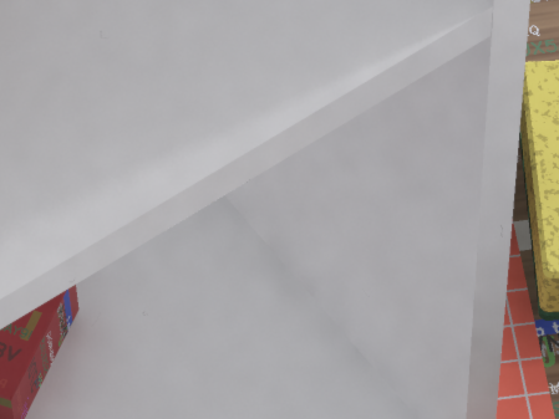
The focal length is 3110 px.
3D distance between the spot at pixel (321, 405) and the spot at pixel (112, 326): 10 cm
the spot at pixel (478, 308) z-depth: 116 cm
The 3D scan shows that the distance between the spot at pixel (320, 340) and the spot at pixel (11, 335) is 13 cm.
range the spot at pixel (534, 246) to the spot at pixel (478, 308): 17 cm
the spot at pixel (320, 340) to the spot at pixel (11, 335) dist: 13 cm
